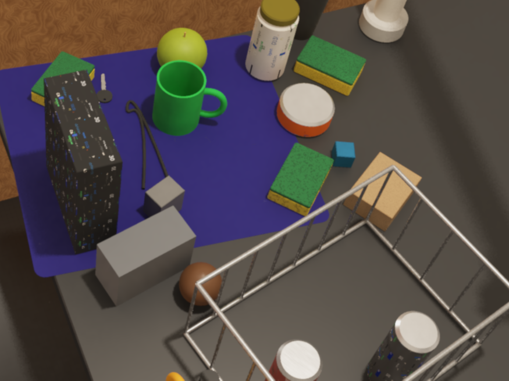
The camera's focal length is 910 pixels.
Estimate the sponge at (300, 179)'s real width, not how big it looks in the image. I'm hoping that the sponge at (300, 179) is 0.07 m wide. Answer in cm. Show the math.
Distance ~ 130.8 cm
Edge pixels: (281, 169), (320, 188)
Size in the image = sqrt((320 - 281)**2 + (188 - 169)**2) = 43 px
Actual size = distance * size in the image / focal length = 130.8 * 43 / 910 = 6.2 cm
